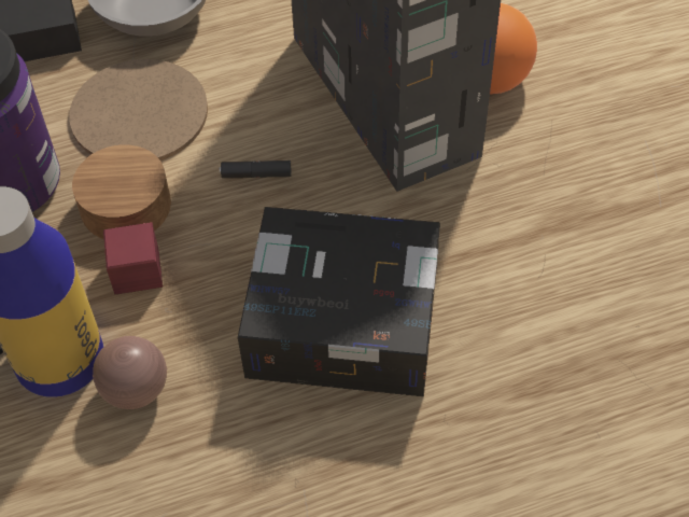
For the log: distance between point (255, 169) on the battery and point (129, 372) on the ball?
about 0.172 m

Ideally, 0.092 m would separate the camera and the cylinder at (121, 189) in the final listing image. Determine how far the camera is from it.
about 0.705 m

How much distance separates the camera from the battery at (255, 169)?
about 0.732 m

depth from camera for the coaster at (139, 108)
about 0.771 m

